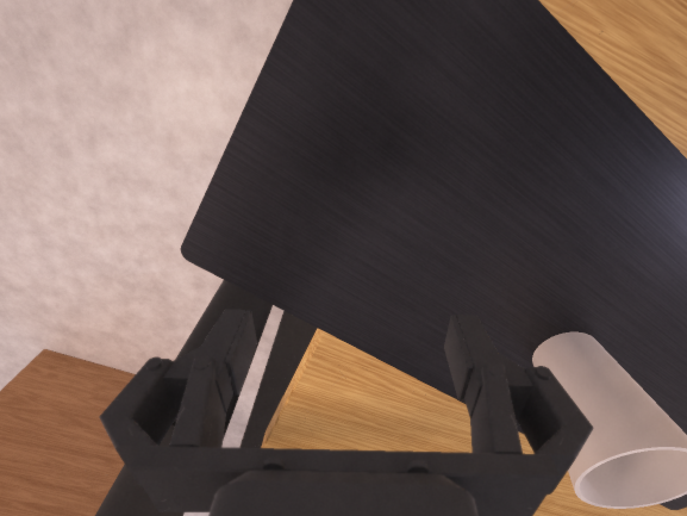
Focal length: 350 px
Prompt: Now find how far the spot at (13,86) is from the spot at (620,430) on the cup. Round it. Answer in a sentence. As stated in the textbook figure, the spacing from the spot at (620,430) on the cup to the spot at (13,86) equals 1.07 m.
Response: A straight line from the spot at (620,430) on the cup to the spot at (13,86) would be 1.07 m long.

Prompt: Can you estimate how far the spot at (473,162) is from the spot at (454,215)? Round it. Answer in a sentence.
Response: Going straight from the spot at (454,215) to the spot at (473,162) covers 0.03 m.

